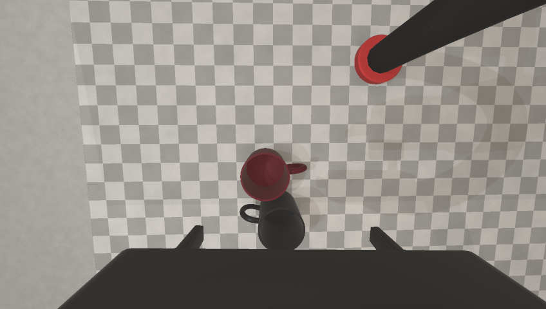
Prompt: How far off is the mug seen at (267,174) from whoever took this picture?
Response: Looks like 45.3 centimetres.

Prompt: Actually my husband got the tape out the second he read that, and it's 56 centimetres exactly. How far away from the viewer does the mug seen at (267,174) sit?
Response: 56 centimetres from the camera.

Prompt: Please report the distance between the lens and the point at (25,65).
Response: It's 160.1 centimetres away.

